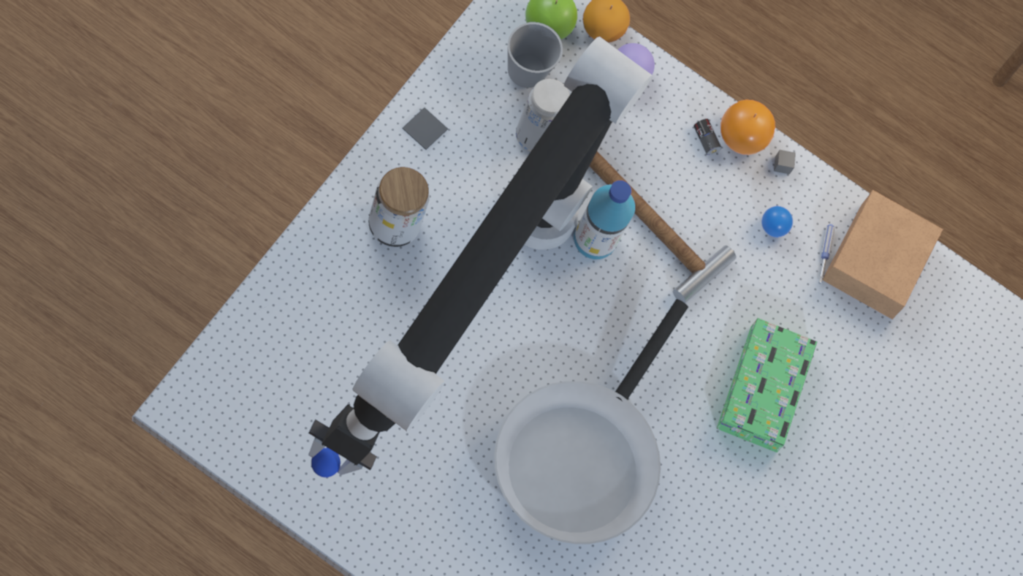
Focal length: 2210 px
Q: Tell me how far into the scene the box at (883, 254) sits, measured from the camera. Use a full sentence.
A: Seen from the camera, the box at (883, 254) lies at a depth of 330 cm.
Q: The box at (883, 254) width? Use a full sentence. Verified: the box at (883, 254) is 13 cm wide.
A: The box at (883, 254) has a width of 13 cm.
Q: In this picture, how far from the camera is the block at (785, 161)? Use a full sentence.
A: The distance between the lens and the block at (785, 161) is 347 cm.
